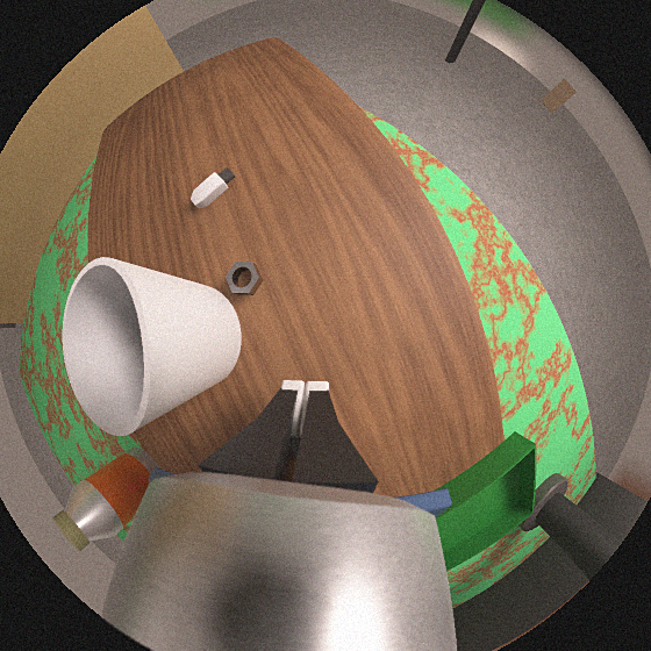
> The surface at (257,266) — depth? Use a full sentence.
The distance from the camera to the surface at (257,266) is 139 mm.
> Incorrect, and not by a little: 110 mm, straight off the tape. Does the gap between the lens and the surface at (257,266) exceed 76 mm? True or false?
True.
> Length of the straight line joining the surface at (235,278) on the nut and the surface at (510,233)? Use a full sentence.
From the surface at (235,278) on the nut to the surface at (510,233) it is 923 mm.
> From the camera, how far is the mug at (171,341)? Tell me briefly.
The mug at (171,341) sits 54 mm from the camera.
